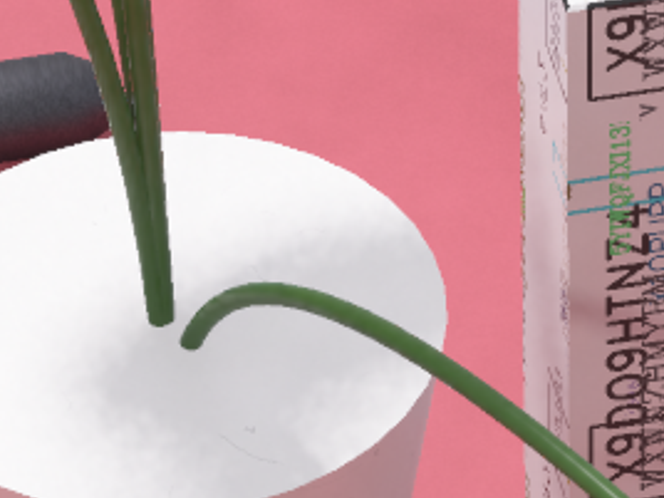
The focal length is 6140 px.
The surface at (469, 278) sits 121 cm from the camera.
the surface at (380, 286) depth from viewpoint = 107.7 cm
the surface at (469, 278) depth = 121 cm
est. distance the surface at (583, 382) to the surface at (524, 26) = 6.4 cm
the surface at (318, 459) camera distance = 104.5 cm
